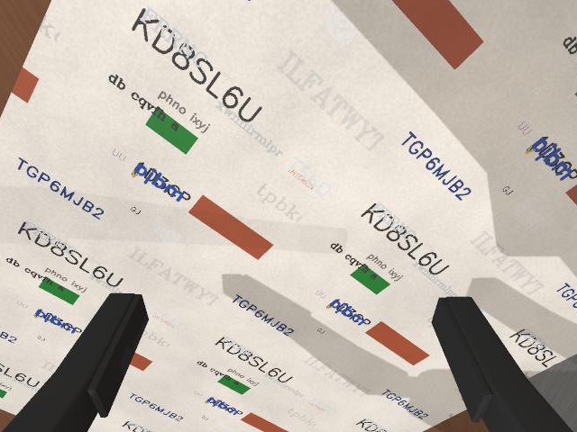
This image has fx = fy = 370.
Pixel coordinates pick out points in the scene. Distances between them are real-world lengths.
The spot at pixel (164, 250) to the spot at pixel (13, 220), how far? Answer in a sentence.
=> The direct distance between the spot at pixel (164, 250) and the spot at pixel (13, 220) works out to 2 inches.
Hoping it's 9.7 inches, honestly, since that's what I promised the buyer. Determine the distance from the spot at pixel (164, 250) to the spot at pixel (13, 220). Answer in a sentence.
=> The segment joining the spot at pixel (164, 250) and the spot at pixel (13, 220) has a length of 2 inches.
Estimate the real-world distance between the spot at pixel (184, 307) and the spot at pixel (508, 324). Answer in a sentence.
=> The segment joining the spot at pixel (184, 307) and the spot at pixel (508, 324) has a length of 4.8 inches.
